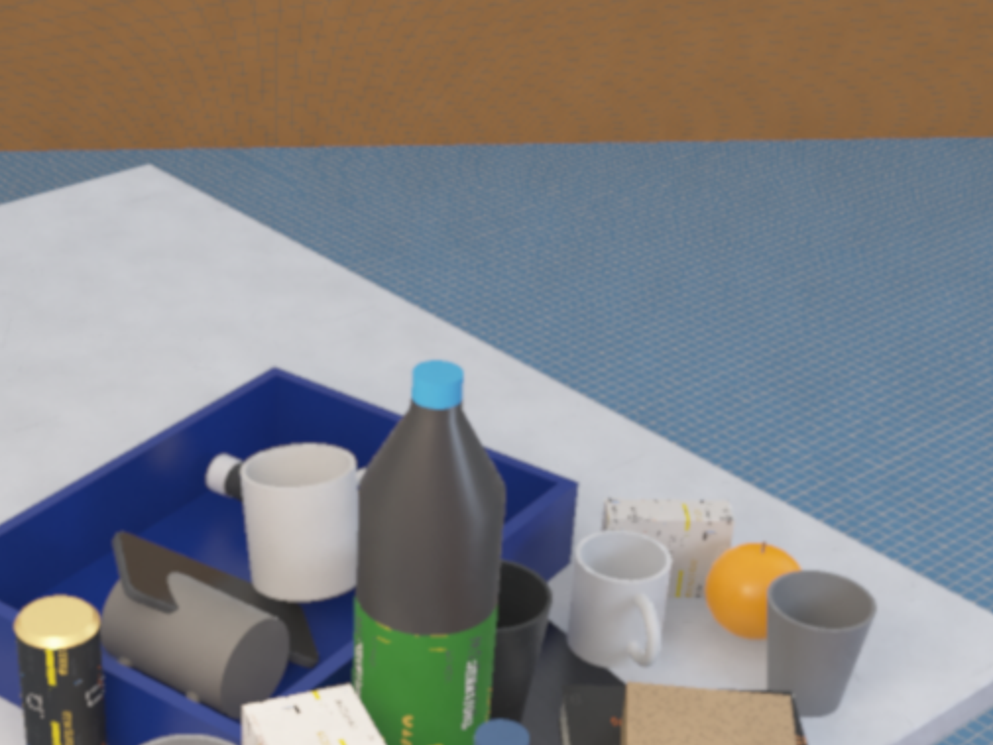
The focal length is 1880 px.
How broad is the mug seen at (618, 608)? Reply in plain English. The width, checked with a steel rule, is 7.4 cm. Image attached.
The physical width of the mug seen at (618, 608) comes out to 7.4 cm.

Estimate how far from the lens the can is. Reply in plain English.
The camera sees the can at a depth of 137.1 cm.

